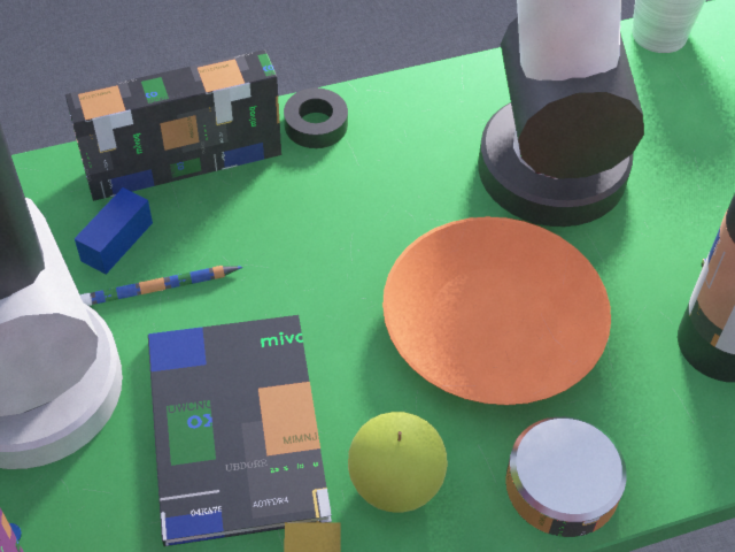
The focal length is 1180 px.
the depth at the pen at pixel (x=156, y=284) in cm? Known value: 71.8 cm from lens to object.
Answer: 71.8
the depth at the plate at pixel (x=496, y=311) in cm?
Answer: 71.6
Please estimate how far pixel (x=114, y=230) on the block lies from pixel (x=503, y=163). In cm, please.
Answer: 24.9
